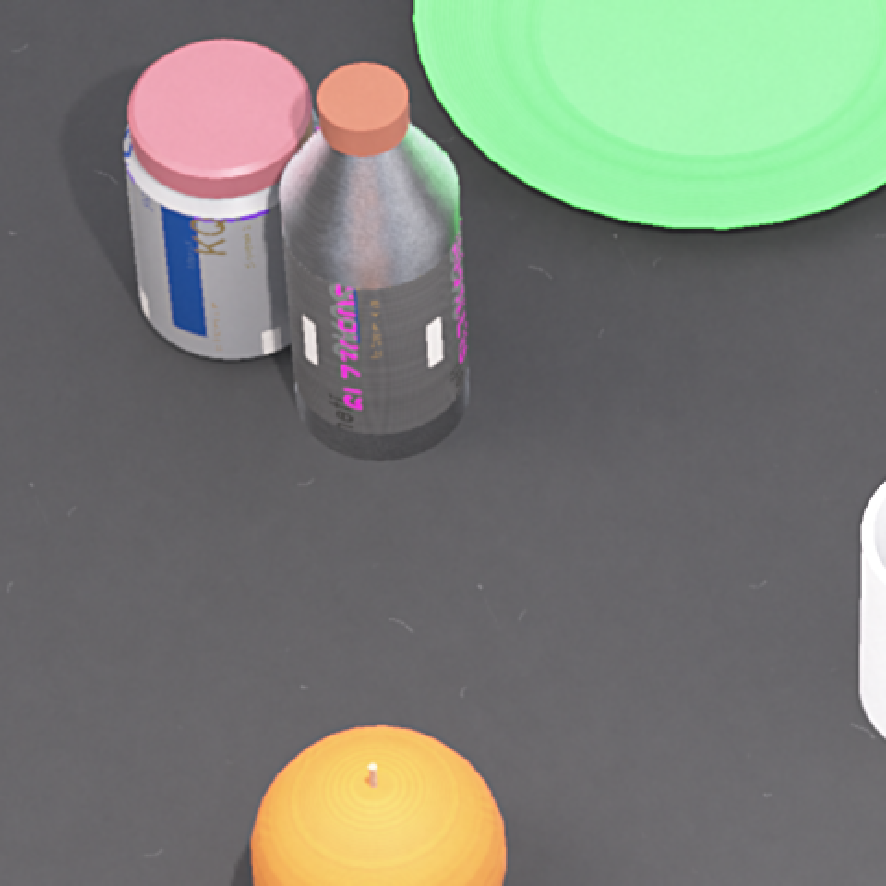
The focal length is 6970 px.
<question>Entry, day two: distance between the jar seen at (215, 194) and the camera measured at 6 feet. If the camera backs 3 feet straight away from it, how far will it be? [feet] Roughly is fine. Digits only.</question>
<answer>9</answer>
